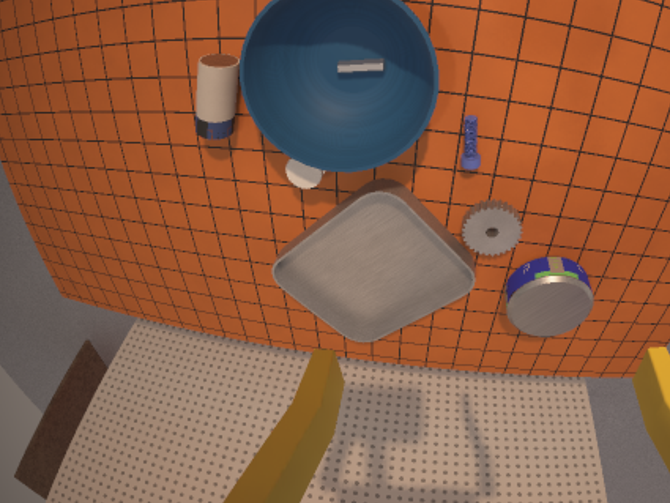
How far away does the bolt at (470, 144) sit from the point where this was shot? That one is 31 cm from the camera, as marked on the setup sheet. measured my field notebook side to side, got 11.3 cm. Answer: 31 cm.
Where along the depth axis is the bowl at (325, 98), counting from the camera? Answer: Roughly 32.1 cm.
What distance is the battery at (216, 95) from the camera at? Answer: Roughly 31.3 cm.
